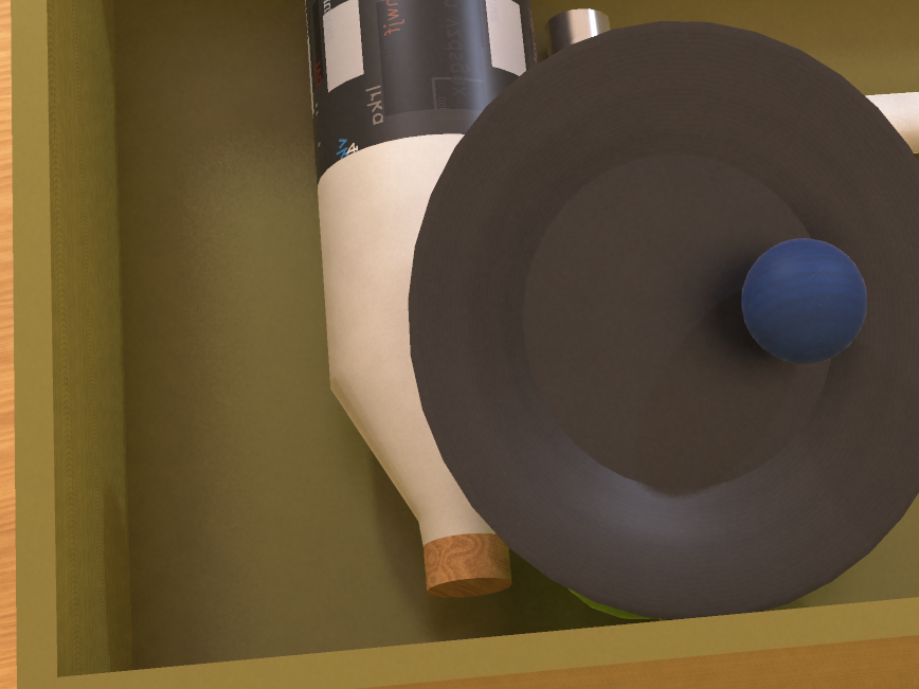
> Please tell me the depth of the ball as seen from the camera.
approx. 661 mm
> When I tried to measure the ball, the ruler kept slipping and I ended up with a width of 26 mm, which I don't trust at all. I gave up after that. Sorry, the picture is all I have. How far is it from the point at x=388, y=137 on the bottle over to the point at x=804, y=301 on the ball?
approx. 166 mm
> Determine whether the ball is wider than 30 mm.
yes
